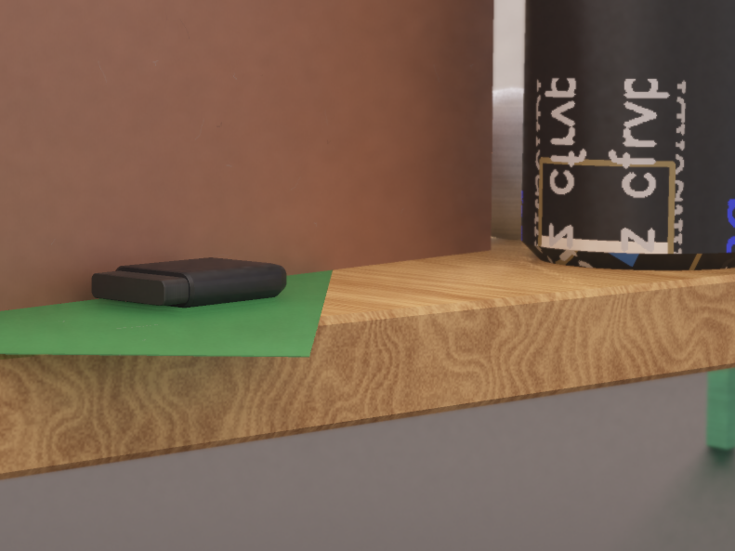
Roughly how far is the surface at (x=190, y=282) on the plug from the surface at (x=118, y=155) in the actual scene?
48 mm

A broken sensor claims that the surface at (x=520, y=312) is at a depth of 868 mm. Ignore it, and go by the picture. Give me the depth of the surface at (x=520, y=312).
545 mm

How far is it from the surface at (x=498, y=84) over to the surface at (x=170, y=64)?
4092 mm

